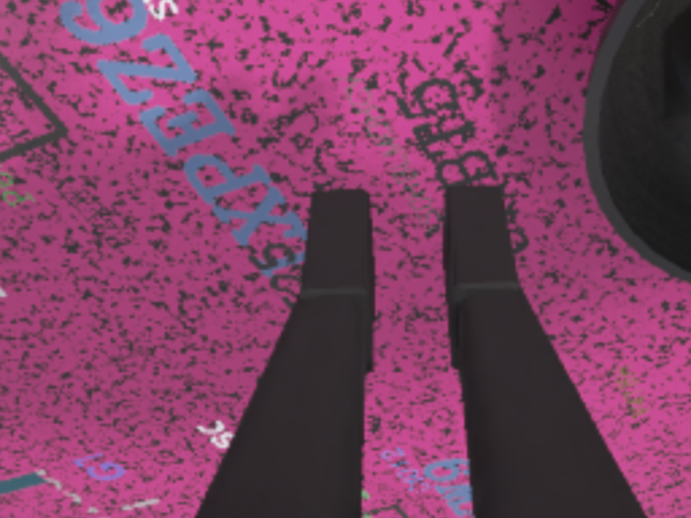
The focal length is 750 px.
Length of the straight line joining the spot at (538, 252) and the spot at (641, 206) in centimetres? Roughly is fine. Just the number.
5
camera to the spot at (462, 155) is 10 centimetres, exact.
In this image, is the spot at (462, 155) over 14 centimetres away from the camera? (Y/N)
N
